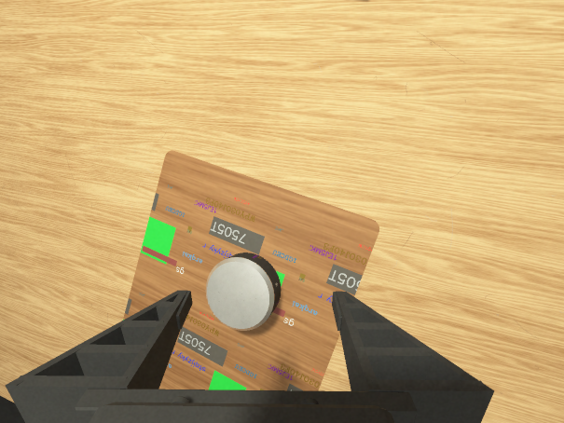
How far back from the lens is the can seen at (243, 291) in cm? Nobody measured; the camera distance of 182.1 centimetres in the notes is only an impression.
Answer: 31.4 centimetres
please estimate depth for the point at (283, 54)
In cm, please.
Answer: 32.1 centimetres
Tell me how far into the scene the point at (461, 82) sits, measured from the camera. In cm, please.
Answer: 27.5 centimetres
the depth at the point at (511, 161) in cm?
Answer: 26.8 centimetres
